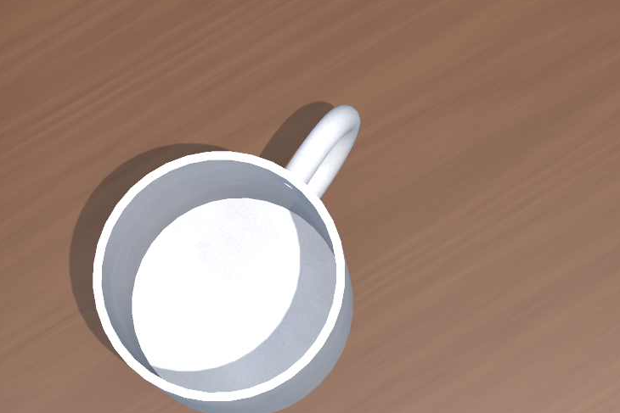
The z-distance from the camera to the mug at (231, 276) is 0.79 m.
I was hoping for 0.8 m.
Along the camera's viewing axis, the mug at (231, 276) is 0.79 m out.
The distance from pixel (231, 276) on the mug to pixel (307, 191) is 0.08 m.
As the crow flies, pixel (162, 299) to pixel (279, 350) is 0.05 m.
